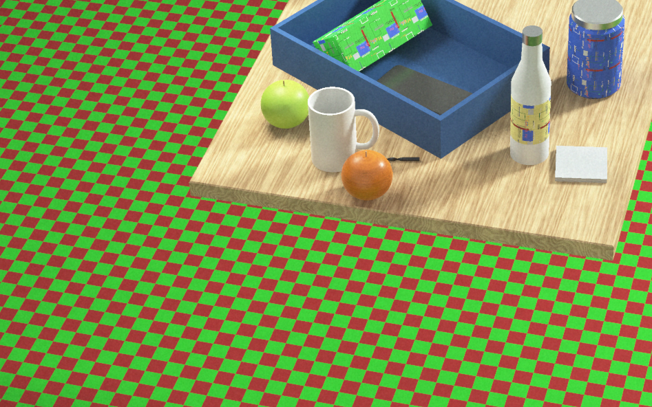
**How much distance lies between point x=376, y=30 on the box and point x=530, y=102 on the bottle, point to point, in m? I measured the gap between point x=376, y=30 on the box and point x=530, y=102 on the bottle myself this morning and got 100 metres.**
It looks closer to 0.36 metres, so I'd double-check that 100 metres.

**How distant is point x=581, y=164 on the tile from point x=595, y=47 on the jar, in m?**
Around 0.2 metres

